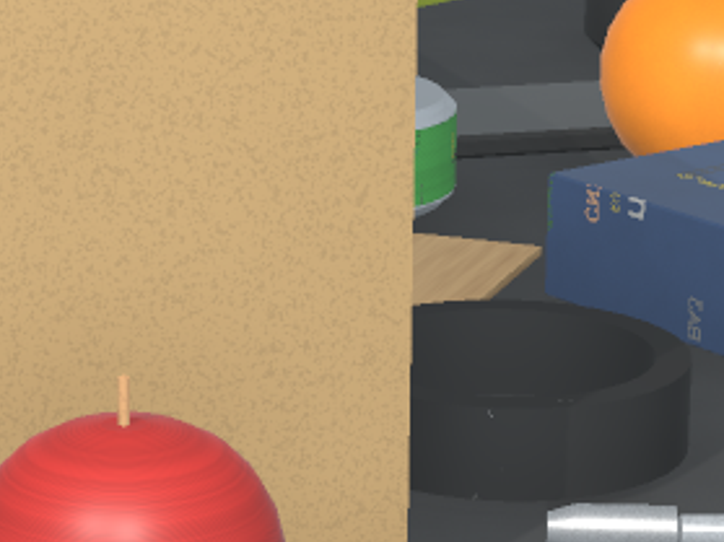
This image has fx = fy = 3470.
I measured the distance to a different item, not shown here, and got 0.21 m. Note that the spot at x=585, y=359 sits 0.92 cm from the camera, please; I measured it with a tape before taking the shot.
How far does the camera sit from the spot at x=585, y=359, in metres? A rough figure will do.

Roughly 0.92 m. The 0.92 cm figure must have the wrong number or unit.

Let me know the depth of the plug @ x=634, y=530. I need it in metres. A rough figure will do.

~0.82 m

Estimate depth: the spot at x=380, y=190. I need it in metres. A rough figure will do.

~0.76 m

